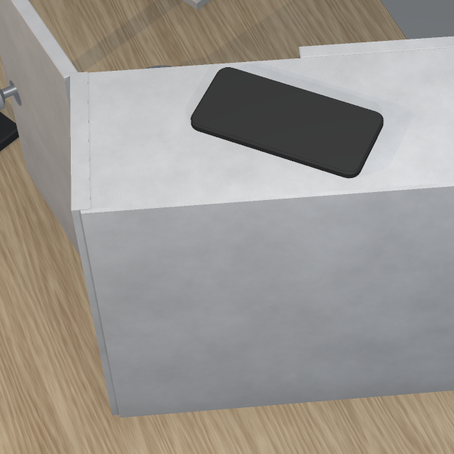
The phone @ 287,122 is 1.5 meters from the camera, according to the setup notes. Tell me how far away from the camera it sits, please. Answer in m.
1.5 meters
